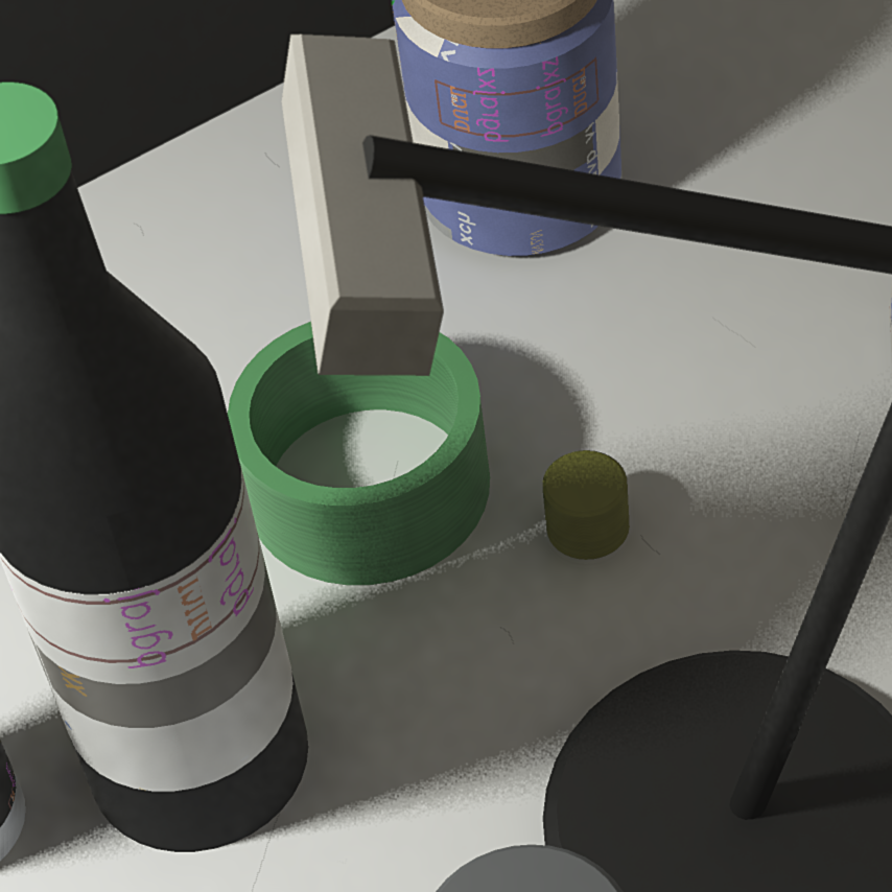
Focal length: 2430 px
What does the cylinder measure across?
3cm
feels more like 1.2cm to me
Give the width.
3cm
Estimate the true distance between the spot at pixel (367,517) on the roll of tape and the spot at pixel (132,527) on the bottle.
18cm
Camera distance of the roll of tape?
85.9cm
